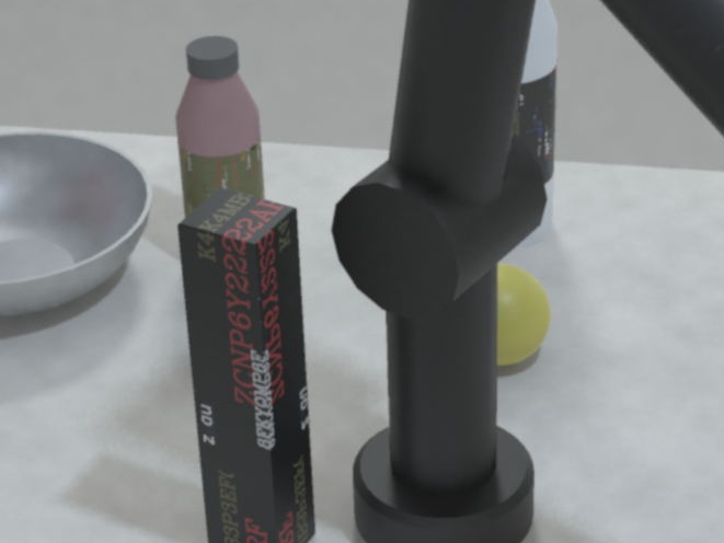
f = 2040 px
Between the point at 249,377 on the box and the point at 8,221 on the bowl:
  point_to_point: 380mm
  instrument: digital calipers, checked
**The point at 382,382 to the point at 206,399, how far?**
About 190mm

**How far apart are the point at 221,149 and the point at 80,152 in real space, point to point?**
About 136mm

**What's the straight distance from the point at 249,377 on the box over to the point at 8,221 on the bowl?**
380mm

